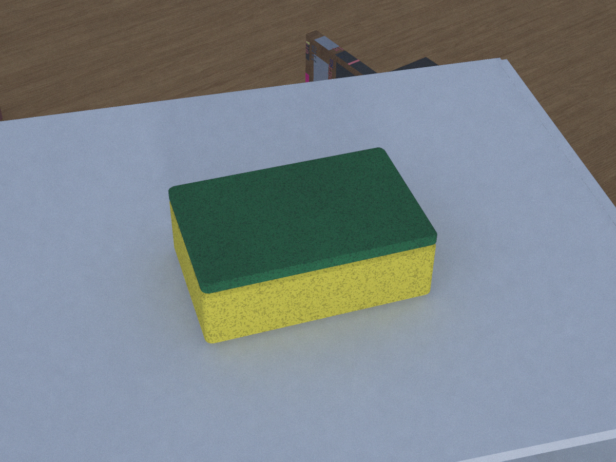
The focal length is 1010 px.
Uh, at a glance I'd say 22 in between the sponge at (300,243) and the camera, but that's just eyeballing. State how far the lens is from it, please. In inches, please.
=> around 18.3 in
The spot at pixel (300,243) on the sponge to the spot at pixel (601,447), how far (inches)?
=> around 9.9 in
